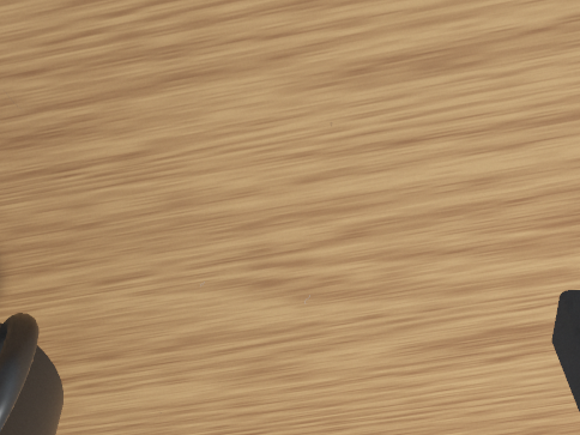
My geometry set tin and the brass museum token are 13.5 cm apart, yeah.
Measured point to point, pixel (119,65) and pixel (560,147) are 13.9 cm apart.
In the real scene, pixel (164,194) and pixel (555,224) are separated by 12.9 cm, point to point.
